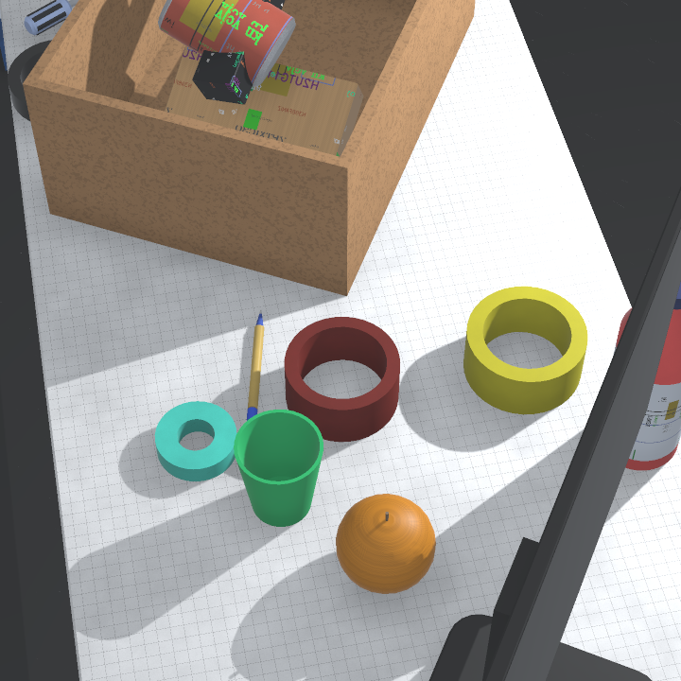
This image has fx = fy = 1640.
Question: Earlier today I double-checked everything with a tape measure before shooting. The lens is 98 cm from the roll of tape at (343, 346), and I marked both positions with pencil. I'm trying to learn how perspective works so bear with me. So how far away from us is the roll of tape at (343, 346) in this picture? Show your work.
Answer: Distance from the camera ≈ 98.0 cm (from the question)
No estimate is needed, so the answer is 98.0 cm.
